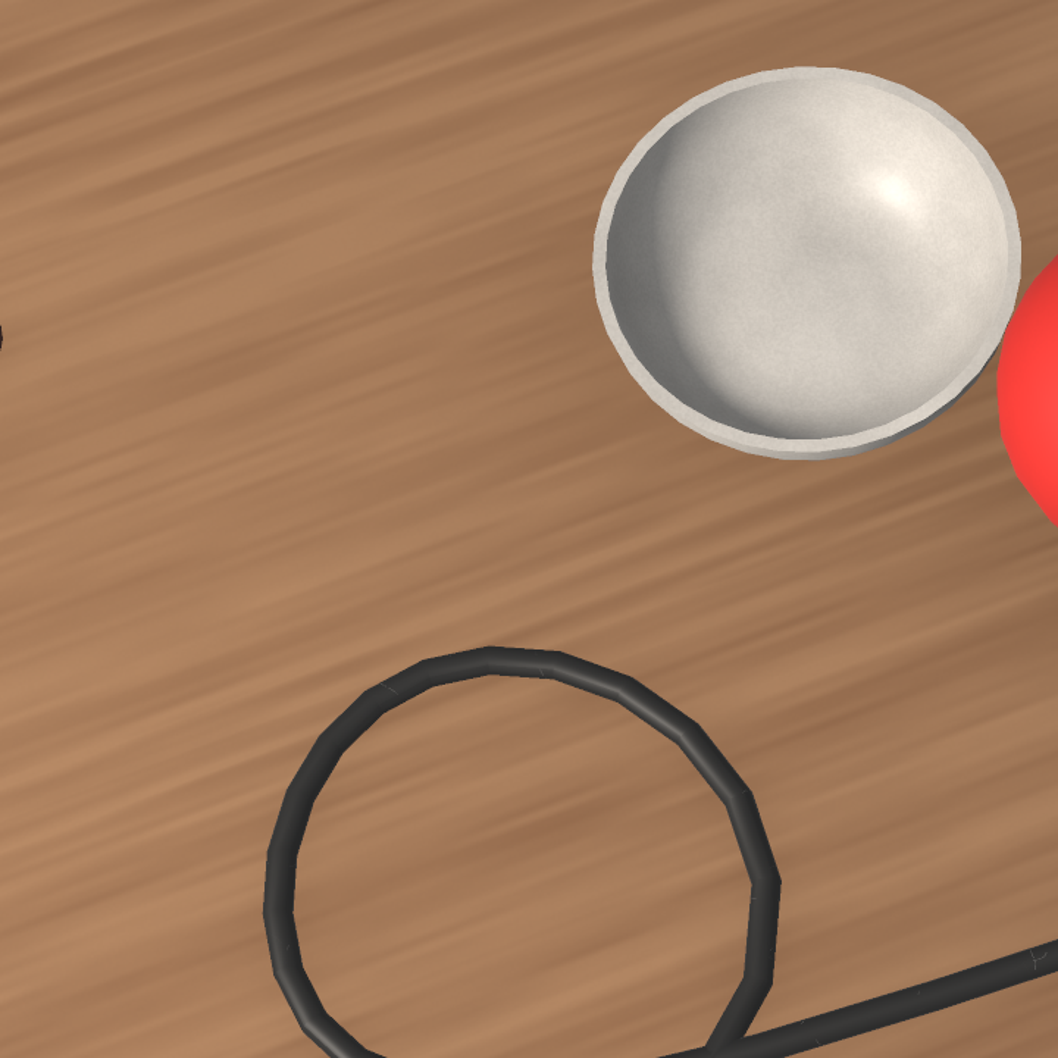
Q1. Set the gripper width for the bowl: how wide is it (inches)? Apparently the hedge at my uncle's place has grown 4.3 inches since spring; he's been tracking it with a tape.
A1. ~3.8 inches

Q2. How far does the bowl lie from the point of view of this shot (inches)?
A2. ~41.5 inches

